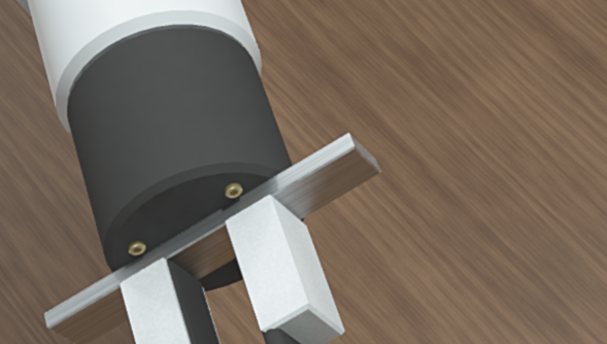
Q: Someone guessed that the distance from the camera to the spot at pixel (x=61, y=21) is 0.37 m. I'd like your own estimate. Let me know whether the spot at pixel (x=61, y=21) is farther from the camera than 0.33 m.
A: yes
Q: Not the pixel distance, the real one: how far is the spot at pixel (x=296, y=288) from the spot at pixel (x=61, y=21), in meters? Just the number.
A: 0.124
